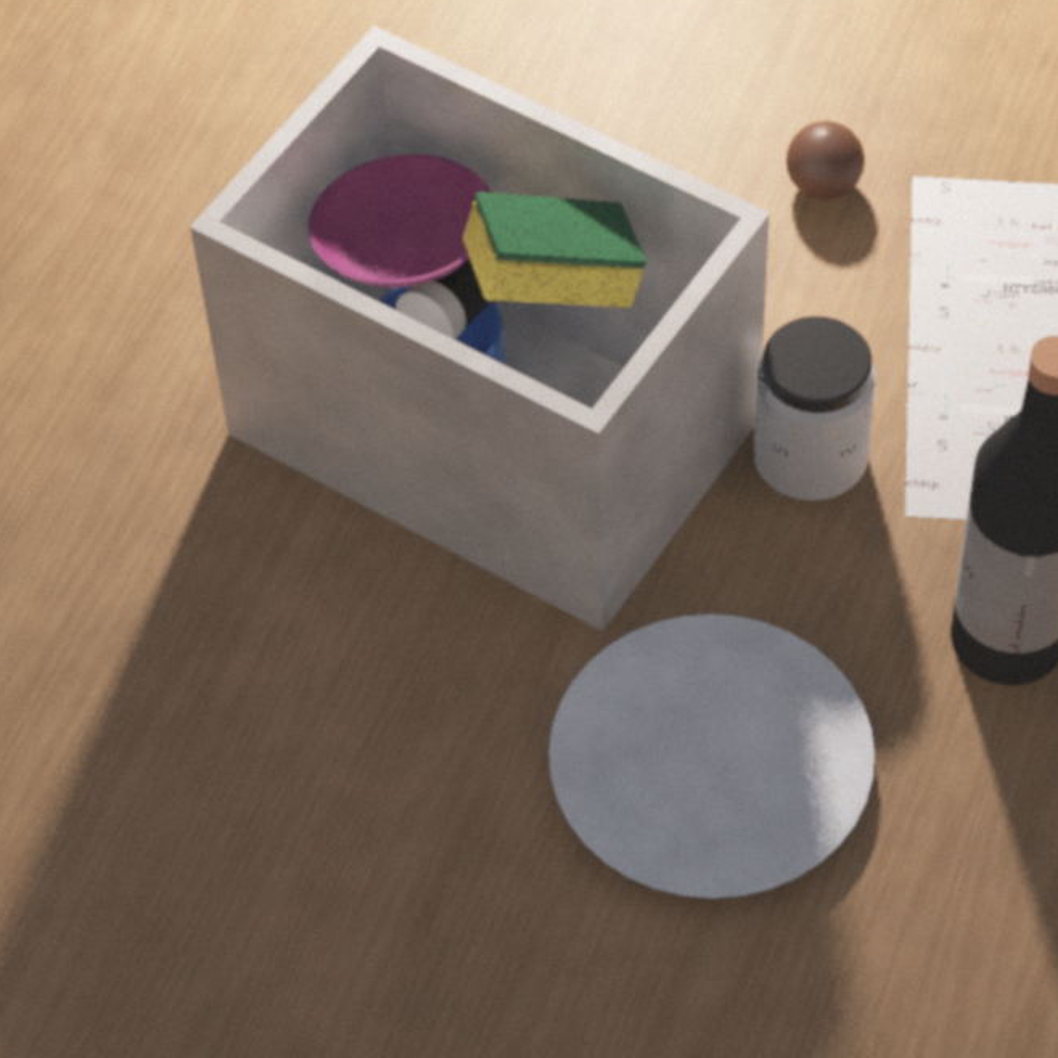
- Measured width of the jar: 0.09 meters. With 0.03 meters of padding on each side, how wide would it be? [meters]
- 0.15 meters
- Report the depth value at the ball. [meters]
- ~2.66 meters
